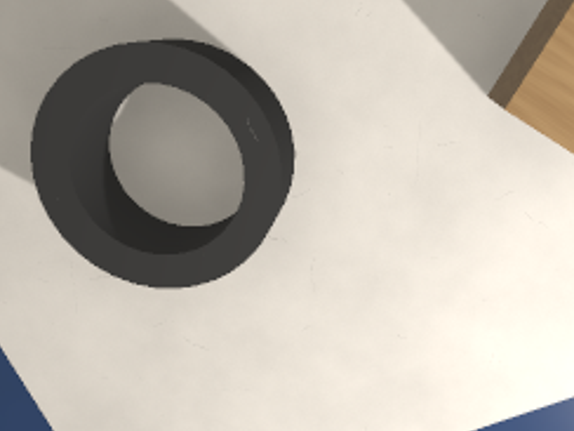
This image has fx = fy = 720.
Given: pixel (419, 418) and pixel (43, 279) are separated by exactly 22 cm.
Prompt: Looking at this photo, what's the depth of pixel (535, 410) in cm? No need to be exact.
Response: The camera is 39 cm from pixel (535, 410).

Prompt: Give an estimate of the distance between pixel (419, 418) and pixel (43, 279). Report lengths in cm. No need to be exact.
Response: 22 cm, going by the figure you gave.

